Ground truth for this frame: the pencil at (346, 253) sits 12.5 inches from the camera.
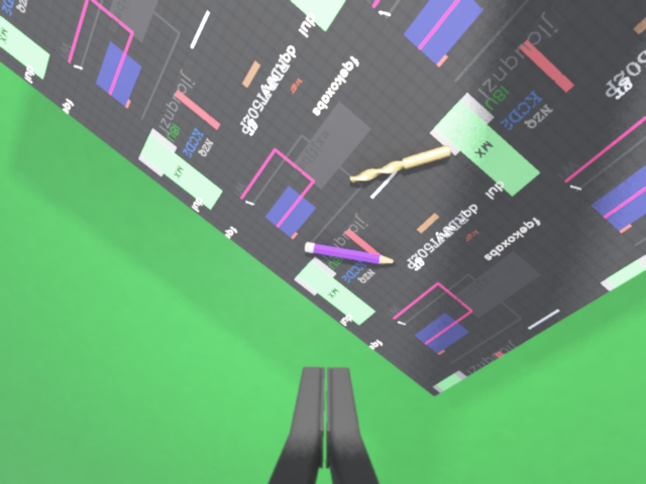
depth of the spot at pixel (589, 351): 43.9 inches
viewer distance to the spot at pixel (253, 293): 51.8 inches
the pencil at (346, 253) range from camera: 12.5 inches
